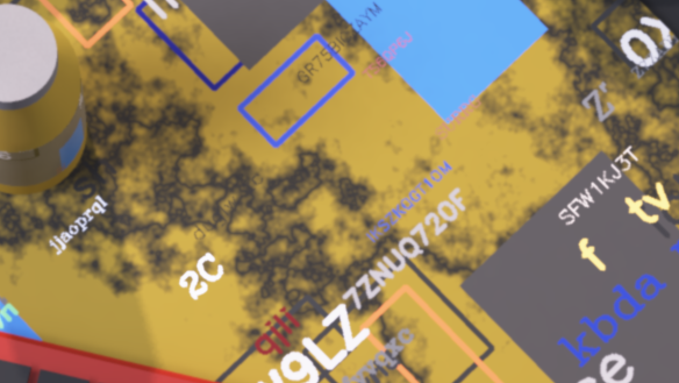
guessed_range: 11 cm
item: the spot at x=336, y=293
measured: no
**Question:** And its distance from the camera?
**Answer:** About 179 cm from the camera.

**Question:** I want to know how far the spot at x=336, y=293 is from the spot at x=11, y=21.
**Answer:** Straight line: 17 cm.

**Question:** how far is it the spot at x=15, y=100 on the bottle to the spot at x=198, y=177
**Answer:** About 13 cm.

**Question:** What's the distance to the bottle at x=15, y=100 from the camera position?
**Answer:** 167 cm, roughly.

